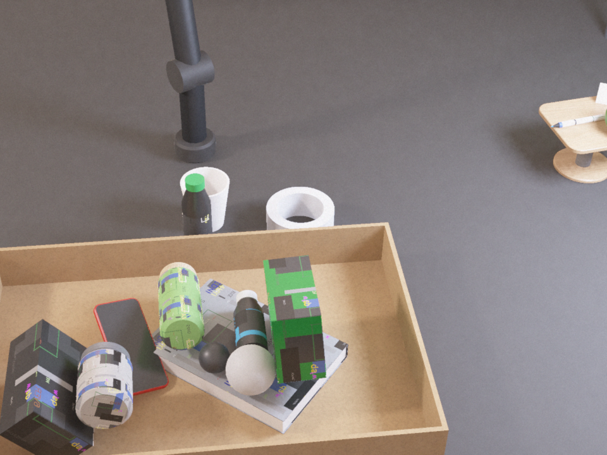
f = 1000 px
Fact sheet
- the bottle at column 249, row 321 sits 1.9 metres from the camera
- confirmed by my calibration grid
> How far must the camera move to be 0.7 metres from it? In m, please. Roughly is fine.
1.2
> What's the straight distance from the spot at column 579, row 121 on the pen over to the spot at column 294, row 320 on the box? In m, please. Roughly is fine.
1
